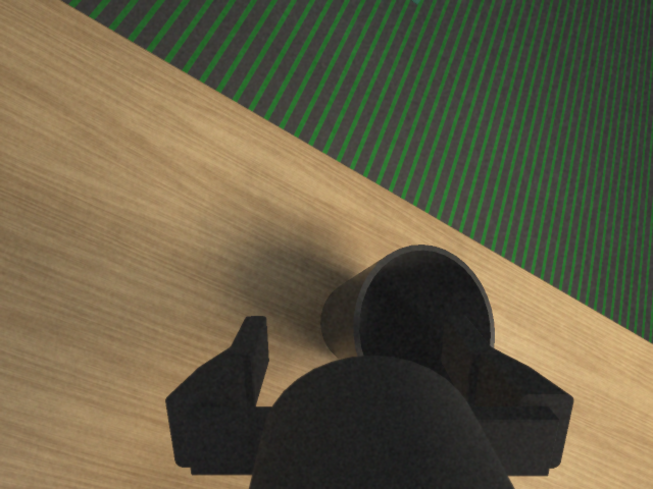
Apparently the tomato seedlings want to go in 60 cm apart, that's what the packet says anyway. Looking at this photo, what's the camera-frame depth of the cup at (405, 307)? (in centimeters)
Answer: 23.4 centimeters
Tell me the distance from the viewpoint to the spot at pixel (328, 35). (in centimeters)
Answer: 105.8 centimeters
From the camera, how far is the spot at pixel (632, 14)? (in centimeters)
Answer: 176.1 centimeters
